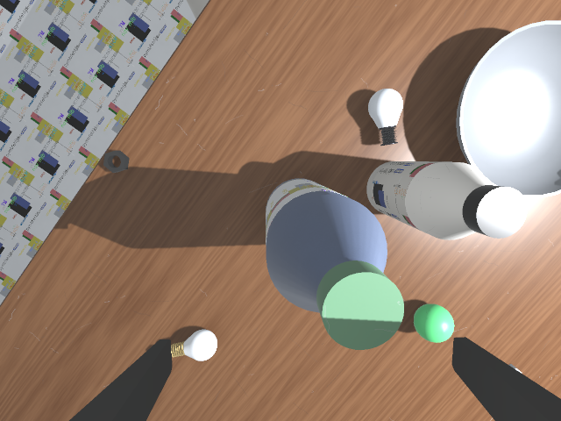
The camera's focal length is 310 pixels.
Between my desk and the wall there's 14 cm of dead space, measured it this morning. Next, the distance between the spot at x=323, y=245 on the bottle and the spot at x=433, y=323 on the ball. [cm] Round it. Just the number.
25

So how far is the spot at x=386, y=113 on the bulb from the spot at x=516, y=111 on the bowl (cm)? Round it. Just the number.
15

